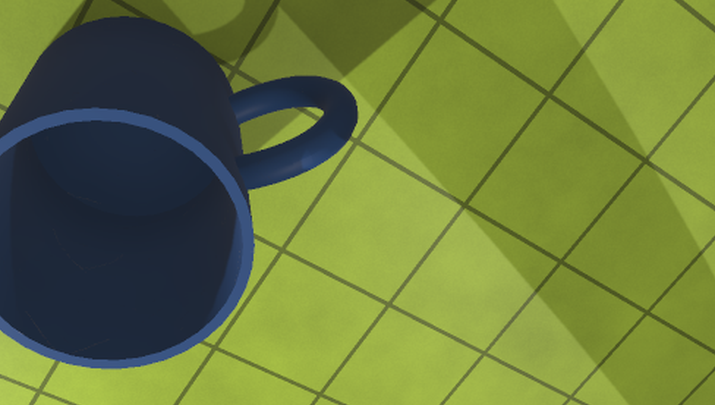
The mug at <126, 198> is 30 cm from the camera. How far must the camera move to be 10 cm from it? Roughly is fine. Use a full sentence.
Going by the figure you gave, it's 20 cm.

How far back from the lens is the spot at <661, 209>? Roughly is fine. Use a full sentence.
Along the camera's viewing axis, the spot at <661, 209> is 35 cm out.

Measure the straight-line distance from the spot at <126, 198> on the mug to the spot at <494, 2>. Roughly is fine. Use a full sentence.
The segment joining the spot at <126, 198> on the mug and the spot at <494, 2> has a length of 15 cm.

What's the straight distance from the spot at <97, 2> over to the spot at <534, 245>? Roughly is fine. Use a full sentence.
Between the spot at <97, 2> and the spot at <534, 245>, the distance is 19 cm.

